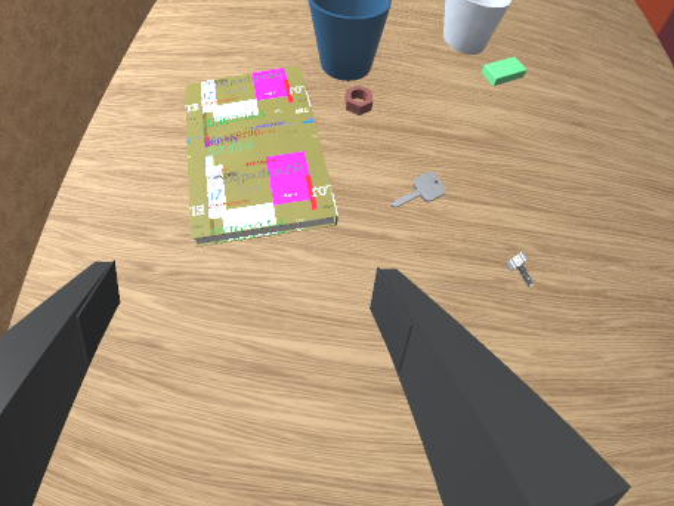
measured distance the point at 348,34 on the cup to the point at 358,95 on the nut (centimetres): 6.8
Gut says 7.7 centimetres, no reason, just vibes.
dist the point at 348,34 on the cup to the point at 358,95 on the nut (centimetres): 6.8
